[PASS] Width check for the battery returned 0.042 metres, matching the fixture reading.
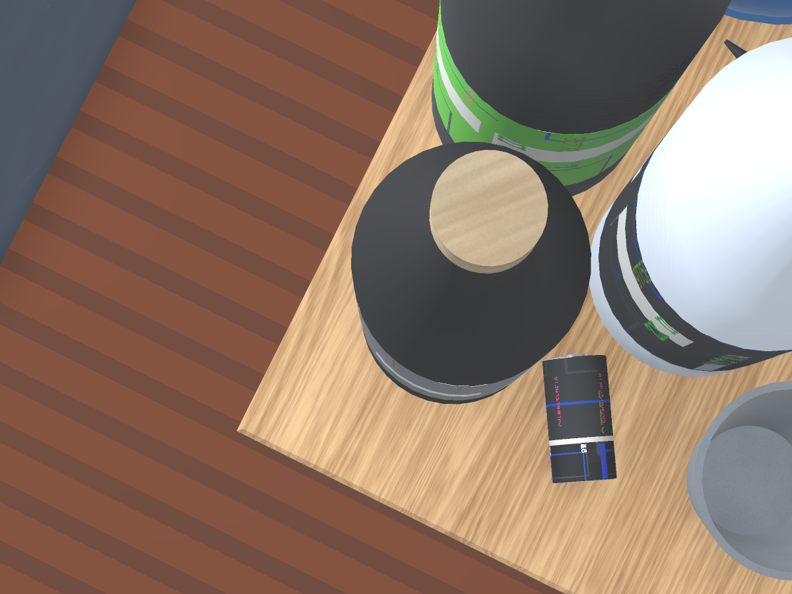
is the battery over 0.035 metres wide Yes
